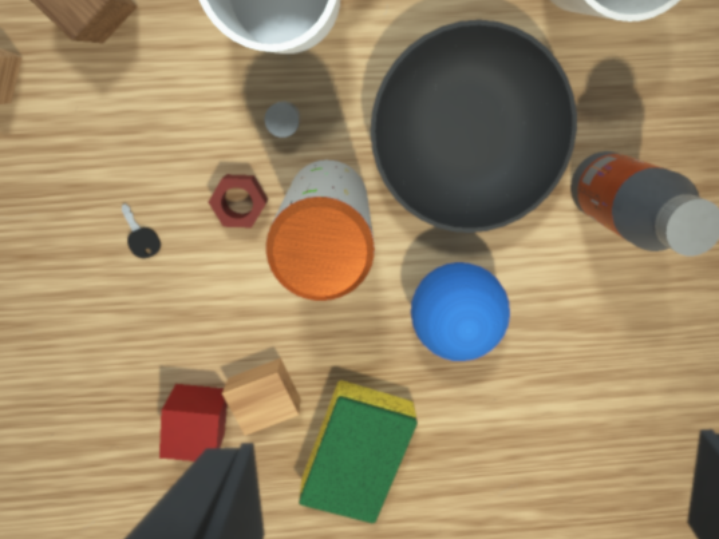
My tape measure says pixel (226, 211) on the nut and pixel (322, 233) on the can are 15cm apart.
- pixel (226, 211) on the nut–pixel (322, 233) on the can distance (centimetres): 15
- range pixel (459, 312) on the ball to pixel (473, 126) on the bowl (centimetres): 13
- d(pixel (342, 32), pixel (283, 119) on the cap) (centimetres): 7
